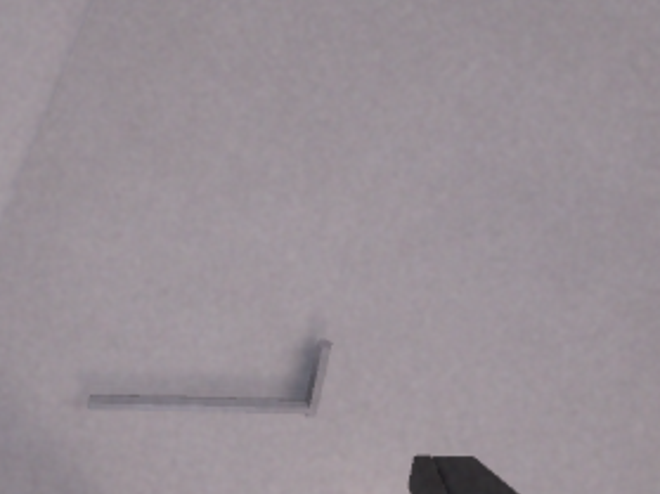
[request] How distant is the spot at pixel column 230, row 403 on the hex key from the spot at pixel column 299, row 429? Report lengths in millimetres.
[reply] Just about 23mm.
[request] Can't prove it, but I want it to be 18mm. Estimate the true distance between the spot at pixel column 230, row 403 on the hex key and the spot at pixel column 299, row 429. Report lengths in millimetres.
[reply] Close to 23mm.
